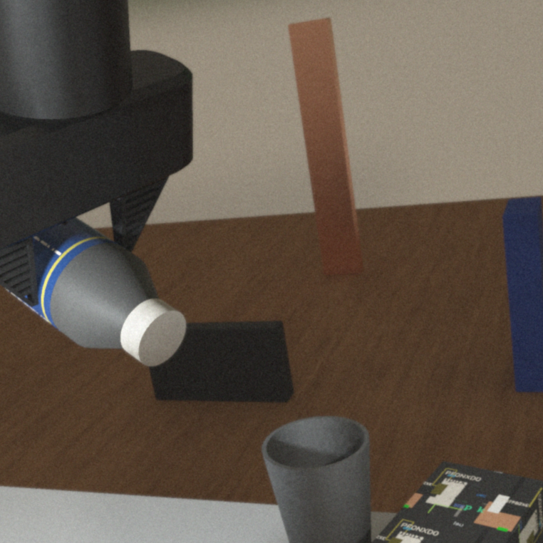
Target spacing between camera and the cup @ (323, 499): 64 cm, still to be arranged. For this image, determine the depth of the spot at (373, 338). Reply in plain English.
Close to 308.8 cm.
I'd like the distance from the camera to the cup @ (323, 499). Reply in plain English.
Somewhere near 54 cm.
